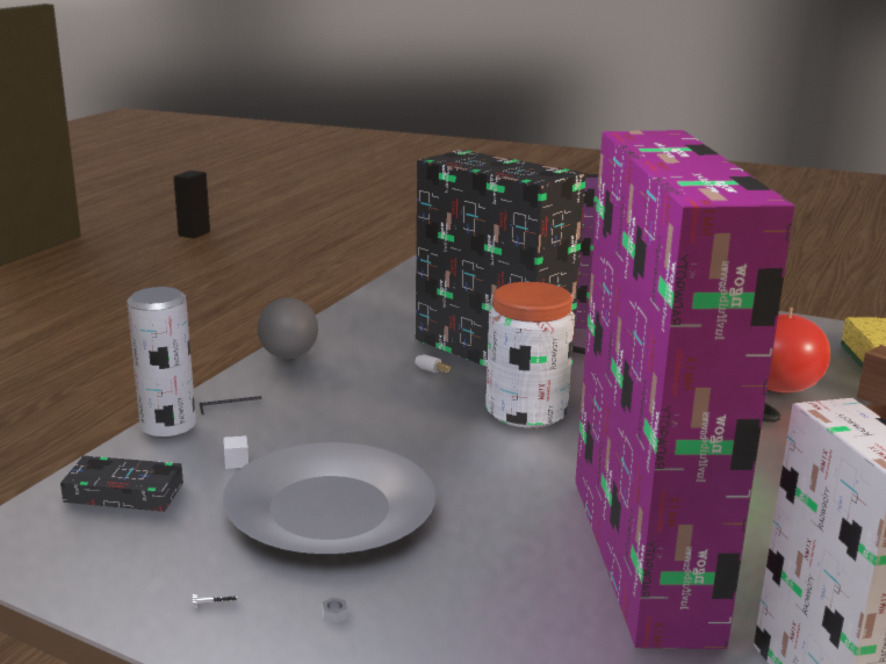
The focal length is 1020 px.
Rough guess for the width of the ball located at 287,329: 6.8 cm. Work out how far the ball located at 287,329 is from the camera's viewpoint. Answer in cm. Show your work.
Physical size ≈ 6.4 cm
Opposite edges: (257, 328), (317, 328)
Size in pixels = 317 − 257 = 60 px
Distance from the camera = focal length × physical size ÷ size in pixels = 1020 × 6.4 ÷ 60 = 108.8 cm
